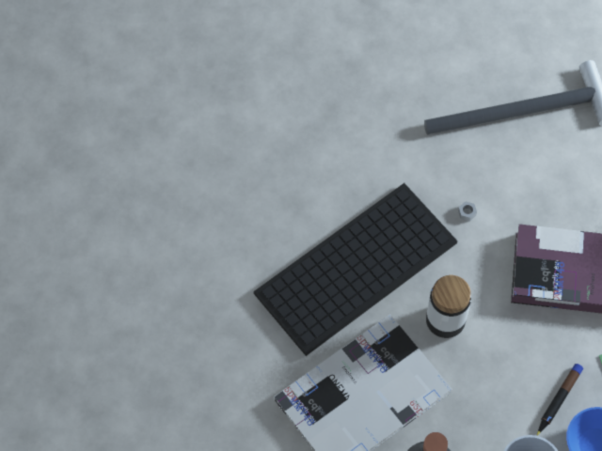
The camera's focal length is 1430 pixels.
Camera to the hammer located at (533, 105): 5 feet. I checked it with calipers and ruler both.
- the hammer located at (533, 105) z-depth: 5 feet
